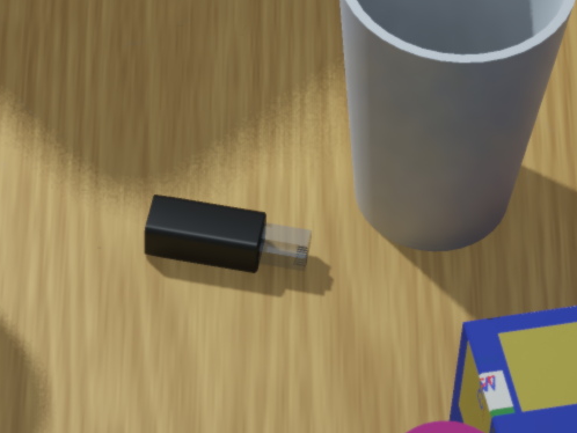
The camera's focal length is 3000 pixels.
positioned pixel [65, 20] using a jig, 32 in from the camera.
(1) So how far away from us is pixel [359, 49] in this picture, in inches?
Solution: 28.1
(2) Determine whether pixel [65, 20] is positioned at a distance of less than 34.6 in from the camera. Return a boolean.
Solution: true
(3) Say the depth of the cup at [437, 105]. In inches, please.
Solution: 28.1
